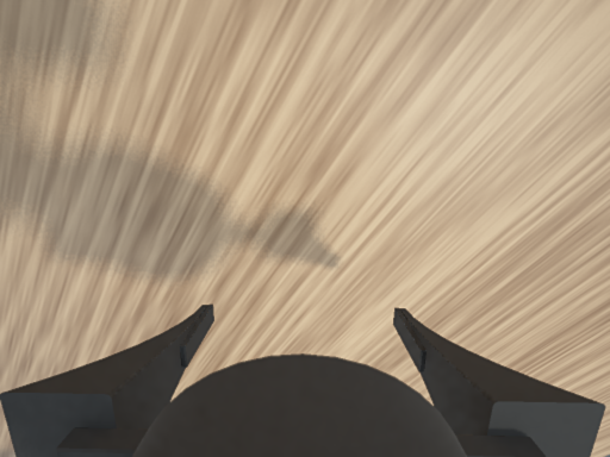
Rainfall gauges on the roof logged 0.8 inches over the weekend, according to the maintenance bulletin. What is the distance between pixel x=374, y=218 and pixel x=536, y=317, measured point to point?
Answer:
About 6.1 inches.
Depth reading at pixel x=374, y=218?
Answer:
About 6.2 inches.
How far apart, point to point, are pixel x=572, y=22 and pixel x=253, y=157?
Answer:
About 5.8 inches.
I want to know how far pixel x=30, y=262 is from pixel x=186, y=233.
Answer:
About 3.8 inches.
